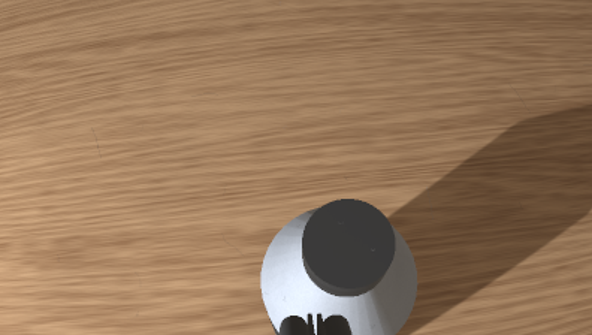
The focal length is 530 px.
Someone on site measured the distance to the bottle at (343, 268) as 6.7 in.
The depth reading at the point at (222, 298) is 12.9 in.
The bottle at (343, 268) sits 6.7 in from the camera.
